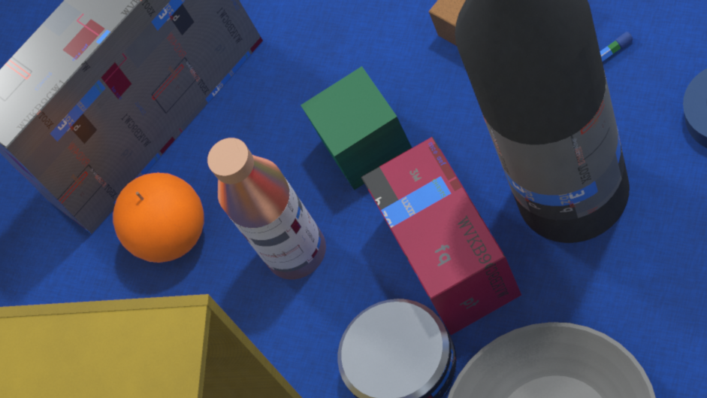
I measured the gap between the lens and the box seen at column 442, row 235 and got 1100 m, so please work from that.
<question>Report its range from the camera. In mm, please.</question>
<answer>1100 m can't be right. It looks like about 1080 mm.</answer>
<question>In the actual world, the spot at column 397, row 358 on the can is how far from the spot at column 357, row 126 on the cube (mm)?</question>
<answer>Around 190 mm.</answer>
